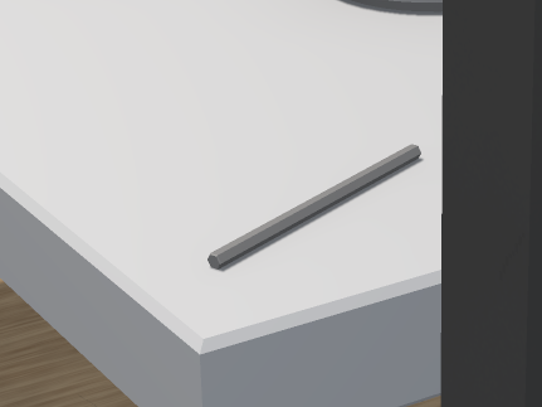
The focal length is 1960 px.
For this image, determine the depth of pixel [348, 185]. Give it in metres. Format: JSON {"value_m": 0.445}
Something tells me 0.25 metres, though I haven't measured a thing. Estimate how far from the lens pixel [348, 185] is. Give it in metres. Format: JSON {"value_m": 0.445}
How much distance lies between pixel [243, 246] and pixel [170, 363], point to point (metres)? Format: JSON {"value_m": 0.034}
